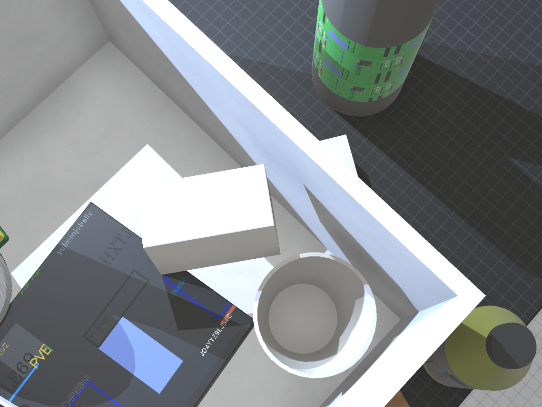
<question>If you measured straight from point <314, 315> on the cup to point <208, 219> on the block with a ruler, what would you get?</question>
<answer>0.16 meters</answer>
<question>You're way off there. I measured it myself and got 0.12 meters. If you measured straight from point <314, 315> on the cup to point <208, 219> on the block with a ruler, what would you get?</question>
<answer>0.12 meters</answer>
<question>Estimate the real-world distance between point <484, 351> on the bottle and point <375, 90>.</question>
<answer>0.183 meters</answer>
